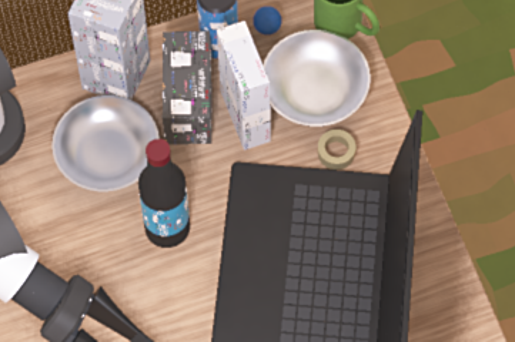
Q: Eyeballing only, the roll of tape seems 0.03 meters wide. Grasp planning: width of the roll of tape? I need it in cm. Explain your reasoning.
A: Distance from the camera ≈ 277.3 cm
Endpoints: (318, 149), (354, 149)
Size in the image = 354 − 318 = 36 px
Focal length ≈ 2090 px
Actual size = distance from the camera × size in the image ÷ focal length = 277.3 × 36 ÷ 2090 = 4.8 cm
